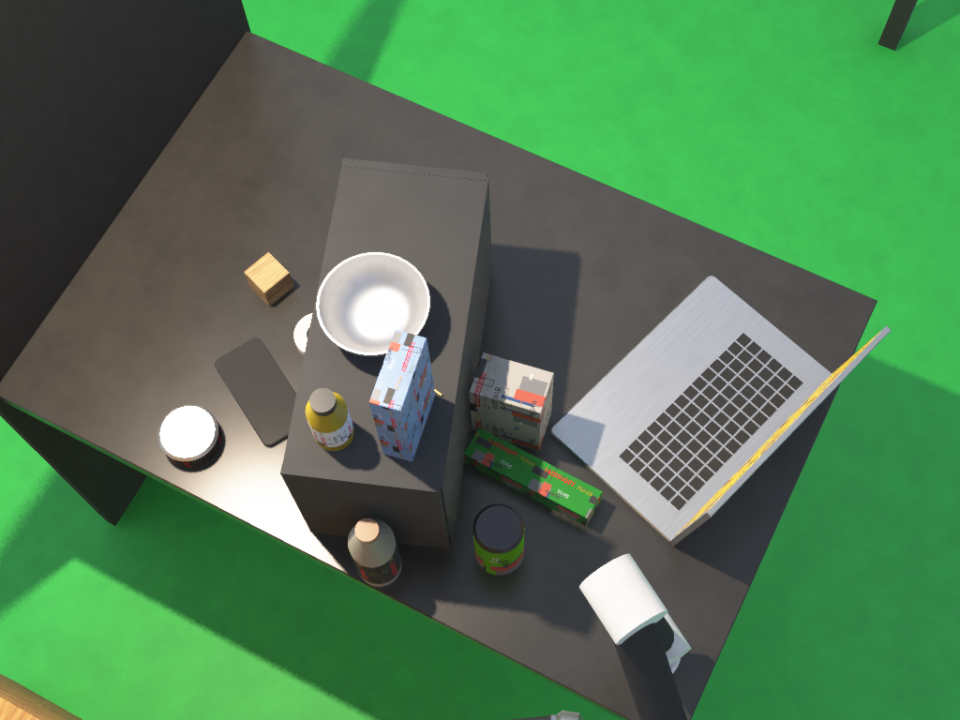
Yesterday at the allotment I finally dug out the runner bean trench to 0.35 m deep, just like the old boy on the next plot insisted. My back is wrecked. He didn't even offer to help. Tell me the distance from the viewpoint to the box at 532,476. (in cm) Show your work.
Actual size ≈ 5.2 cm
Endpoints: (523, 493), (541, 459)
Size in the image = √((541 - 523)² + (493 - 459)²) = 38 px
Focal length ≈ 1340 px
Distance = focal length × actual size / size in the image = 1340 × 5.2 / 38 = 183.4 cm
